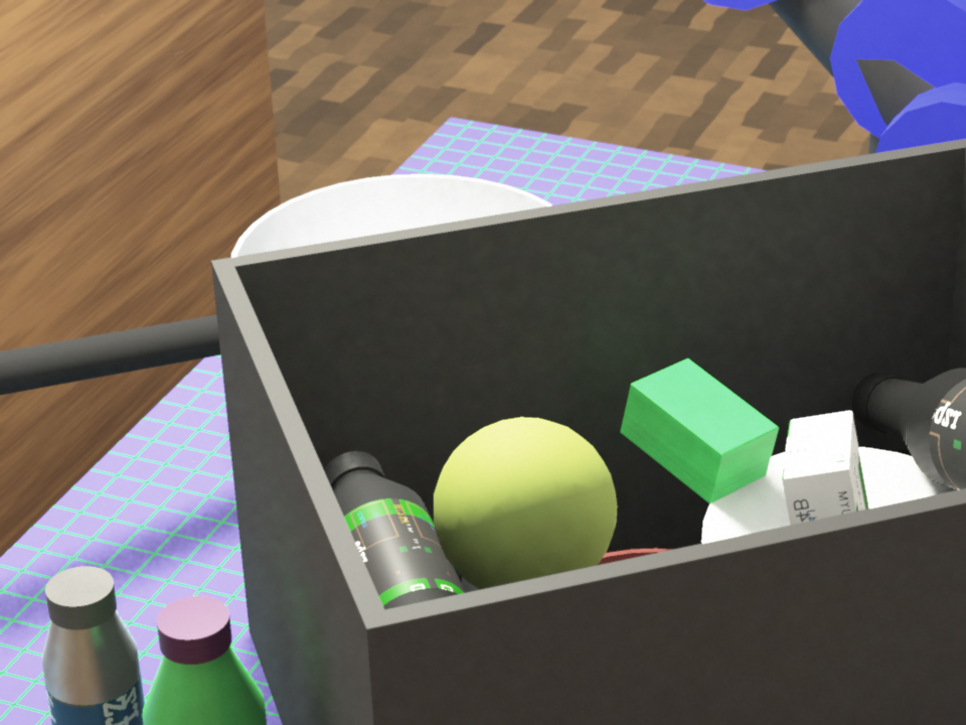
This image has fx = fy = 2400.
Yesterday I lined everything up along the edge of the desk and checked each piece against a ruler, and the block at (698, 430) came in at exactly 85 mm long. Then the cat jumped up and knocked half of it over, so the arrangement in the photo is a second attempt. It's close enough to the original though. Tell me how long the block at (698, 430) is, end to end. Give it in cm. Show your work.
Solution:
True size = 8.5 cm, as given
So the length is 8.5 cm.
